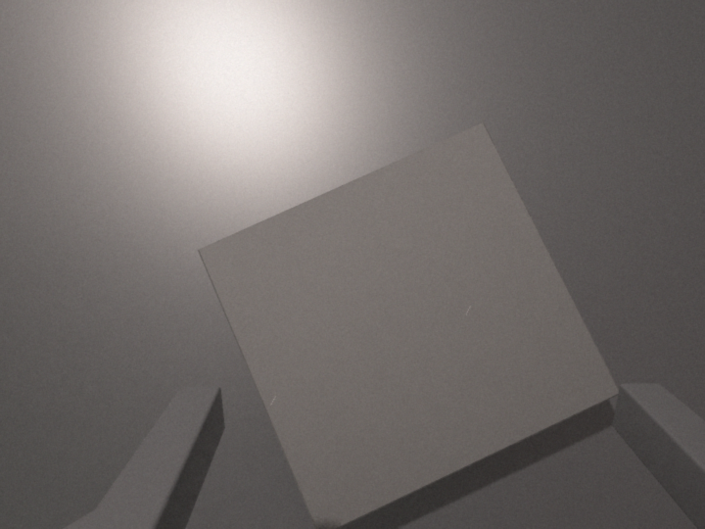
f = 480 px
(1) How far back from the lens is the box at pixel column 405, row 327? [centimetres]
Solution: about 19.3 centimeters
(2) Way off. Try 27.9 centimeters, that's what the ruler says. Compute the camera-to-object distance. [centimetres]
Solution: 27.9 centimeters
